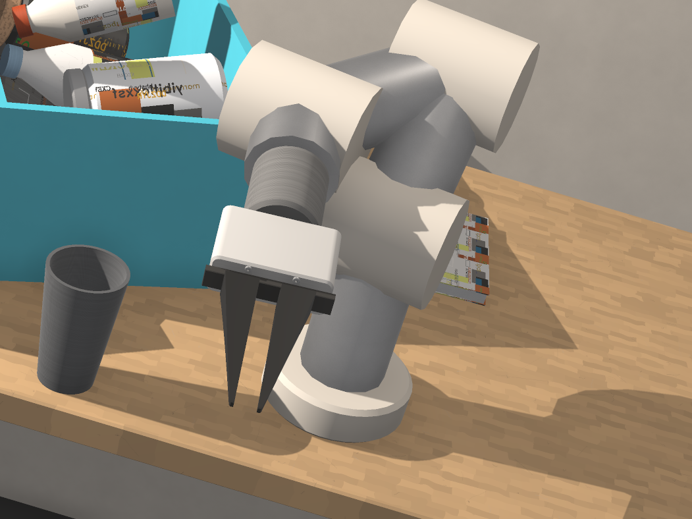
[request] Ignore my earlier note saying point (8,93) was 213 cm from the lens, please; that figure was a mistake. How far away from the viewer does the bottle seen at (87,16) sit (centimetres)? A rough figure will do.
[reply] 149
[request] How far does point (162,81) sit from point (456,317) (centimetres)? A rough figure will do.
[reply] 36
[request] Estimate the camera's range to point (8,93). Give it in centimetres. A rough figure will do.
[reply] 156
